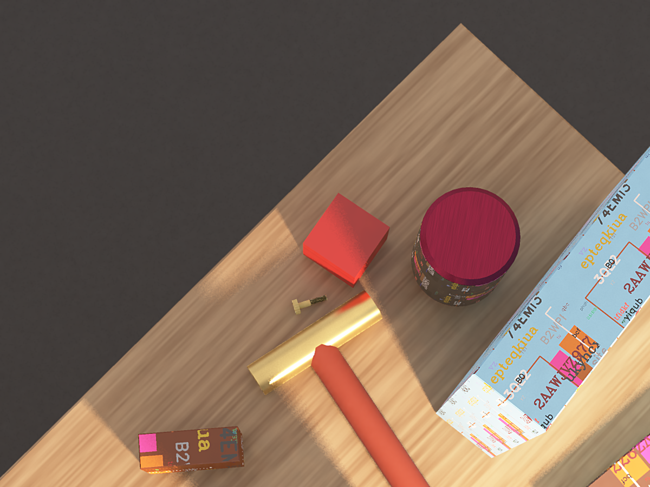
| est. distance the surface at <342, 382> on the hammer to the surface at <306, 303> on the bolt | 7.2 cm |
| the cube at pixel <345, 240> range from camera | 121.4 cm |
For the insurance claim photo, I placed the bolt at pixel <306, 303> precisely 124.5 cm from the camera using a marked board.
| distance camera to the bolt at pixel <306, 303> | 124.5 cm |
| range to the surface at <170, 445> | 114.9 cm |
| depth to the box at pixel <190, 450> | 114.9 cm |
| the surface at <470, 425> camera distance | 115.8 cm |
